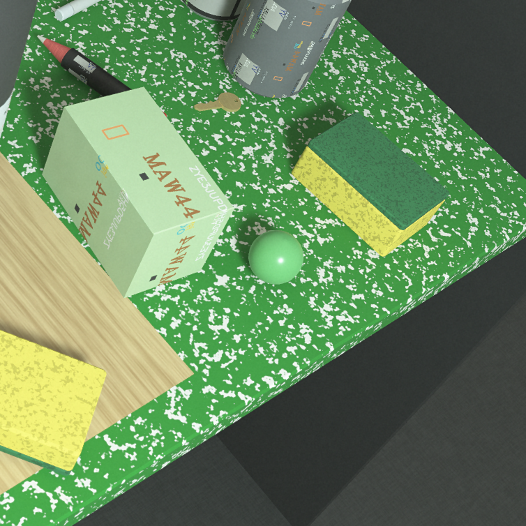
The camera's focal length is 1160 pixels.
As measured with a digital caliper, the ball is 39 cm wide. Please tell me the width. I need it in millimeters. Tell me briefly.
I think there's been a mix-up: it looks like 39 millimeters, not 39 cm.

